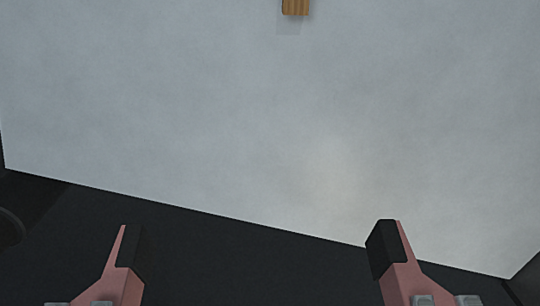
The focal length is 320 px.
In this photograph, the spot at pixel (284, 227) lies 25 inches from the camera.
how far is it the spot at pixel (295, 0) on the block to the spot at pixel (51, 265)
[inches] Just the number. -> 108.7
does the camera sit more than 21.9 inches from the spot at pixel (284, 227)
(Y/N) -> Y
